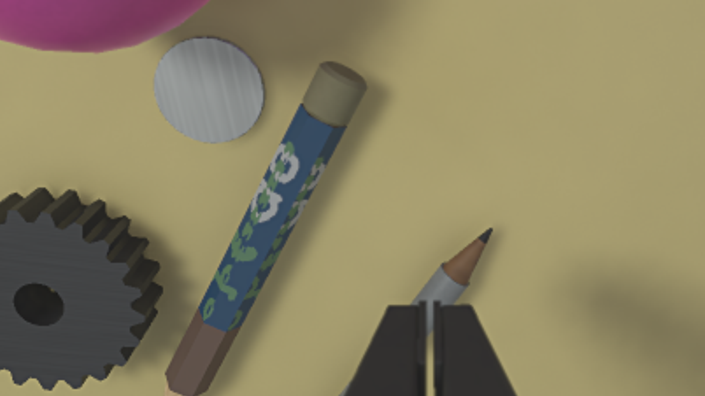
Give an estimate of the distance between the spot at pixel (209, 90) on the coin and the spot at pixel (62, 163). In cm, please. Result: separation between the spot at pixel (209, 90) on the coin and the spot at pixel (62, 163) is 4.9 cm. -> 4.9 cm
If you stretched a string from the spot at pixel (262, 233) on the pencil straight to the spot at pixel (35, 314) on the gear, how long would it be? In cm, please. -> Roughly 7.1 cm
